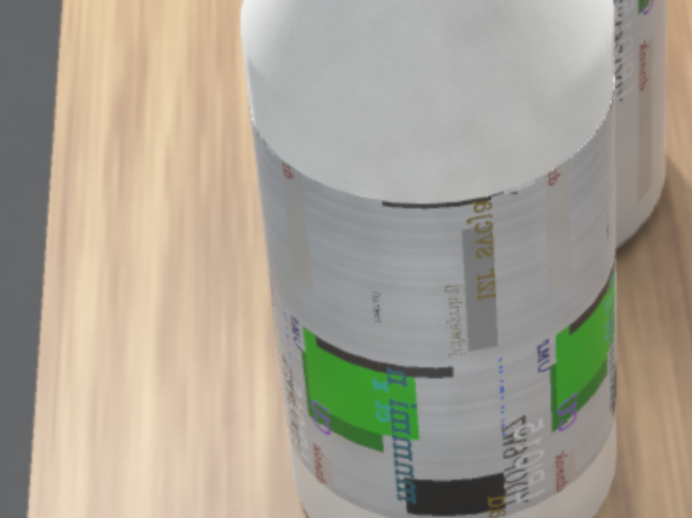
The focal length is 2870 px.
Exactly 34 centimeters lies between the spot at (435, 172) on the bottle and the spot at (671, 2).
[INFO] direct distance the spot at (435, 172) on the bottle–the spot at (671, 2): 34 centimeters
